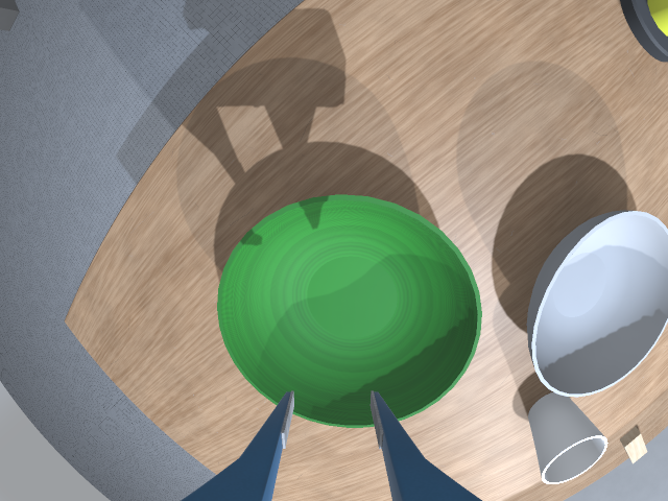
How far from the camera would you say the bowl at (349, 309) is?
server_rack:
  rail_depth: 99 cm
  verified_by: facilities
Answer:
25.5 cm
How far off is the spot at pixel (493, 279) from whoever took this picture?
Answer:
23.5 cm
